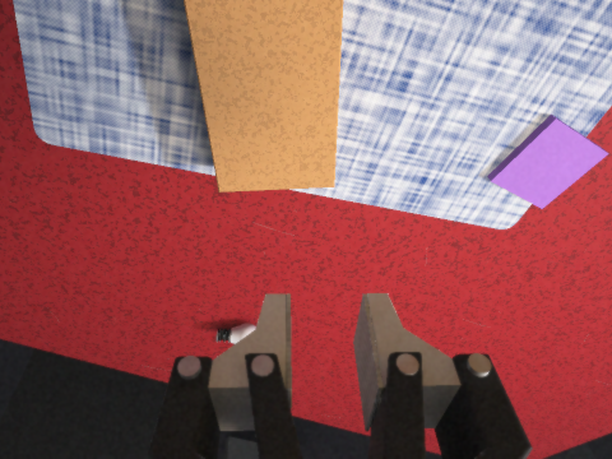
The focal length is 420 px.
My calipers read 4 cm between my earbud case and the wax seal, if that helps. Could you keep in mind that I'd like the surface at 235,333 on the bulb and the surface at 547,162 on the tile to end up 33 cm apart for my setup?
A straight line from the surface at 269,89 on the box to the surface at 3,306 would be 29 cm long.
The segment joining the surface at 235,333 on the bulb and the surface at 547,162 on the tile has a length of 25 cm.
